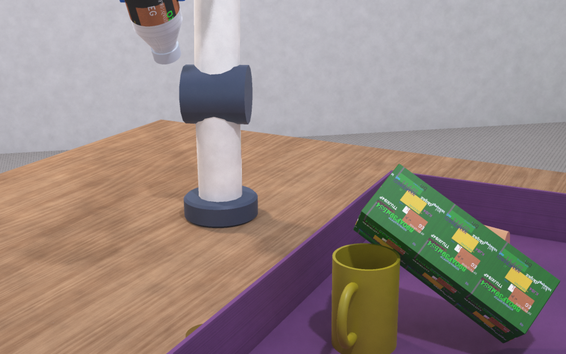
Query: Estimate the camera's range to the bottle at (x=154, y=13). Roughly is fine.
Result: approx. 74 centimetres
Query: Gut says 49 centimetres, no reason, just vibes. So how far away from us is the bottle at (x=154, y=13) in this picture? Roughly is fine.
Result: approx. 74 centimetres
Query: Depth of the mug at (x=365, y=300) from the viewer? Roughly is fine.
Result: approx. 76 centimetres
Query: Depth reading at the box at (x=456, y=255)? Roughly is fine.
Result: approx. 76 centimetres
